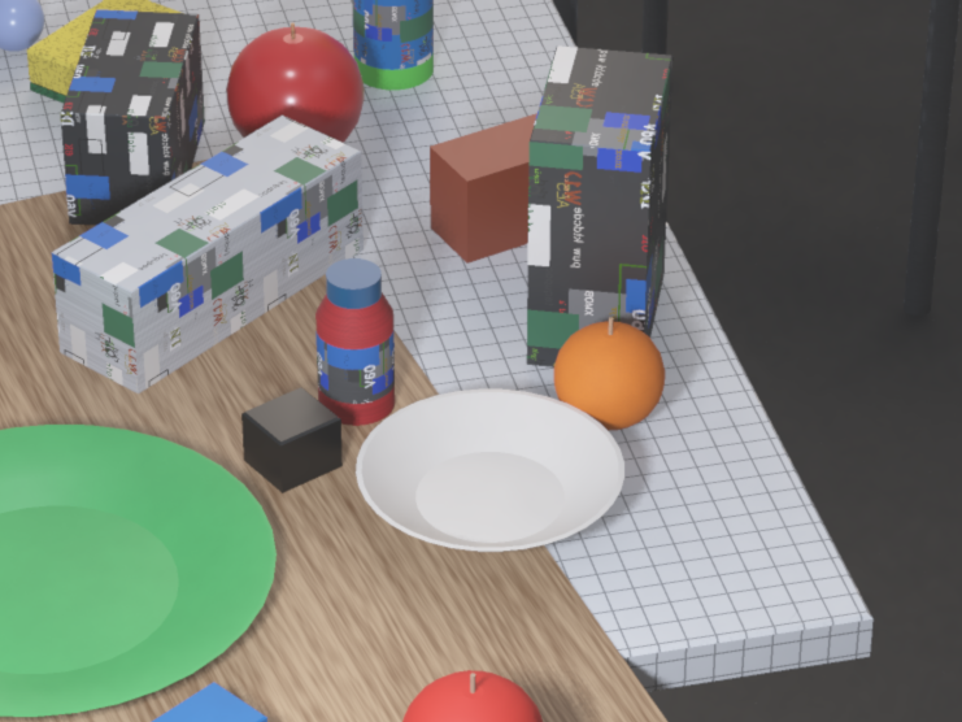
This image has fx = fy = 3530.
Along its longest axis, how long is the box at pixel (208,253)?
0.2 m

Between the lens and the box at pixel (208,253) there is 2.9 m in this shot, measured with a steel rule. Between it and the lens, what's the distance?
2.9 m

